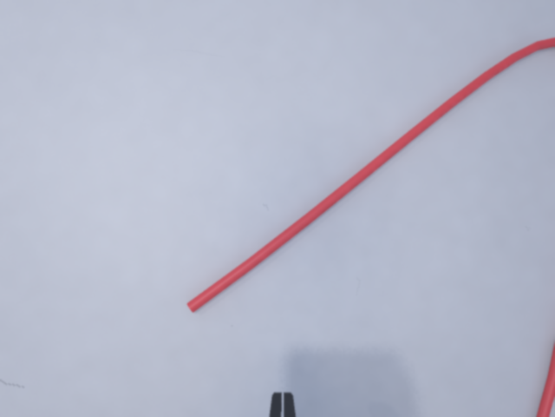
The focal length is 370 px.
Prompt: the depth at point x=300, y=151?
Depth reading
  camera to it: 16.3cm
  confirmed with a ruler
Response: 16.3cm.

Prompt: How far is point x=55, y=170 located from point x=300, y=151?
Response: 9.8cm.

